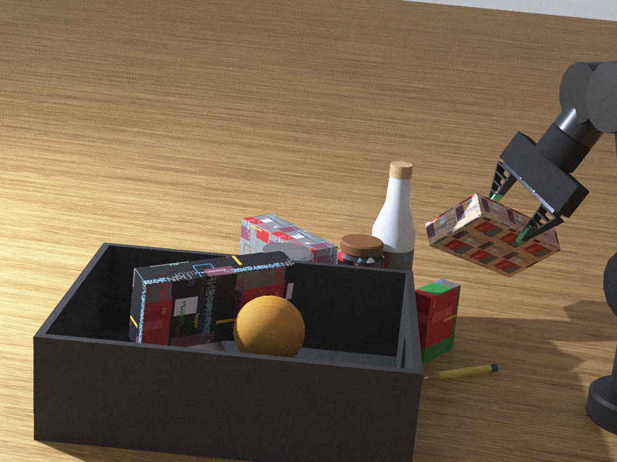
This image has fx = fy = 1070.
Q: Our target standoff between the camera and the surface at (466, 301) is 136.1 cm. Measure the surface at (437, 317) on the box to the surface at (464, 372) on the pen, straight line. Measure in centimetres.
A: ~7.9 cm
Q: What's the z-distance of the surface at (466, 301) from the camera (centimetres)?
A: Somewhere near 160.9 cm.
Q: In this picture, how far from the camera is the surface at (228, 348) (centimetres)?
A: Looks like 138 cm.
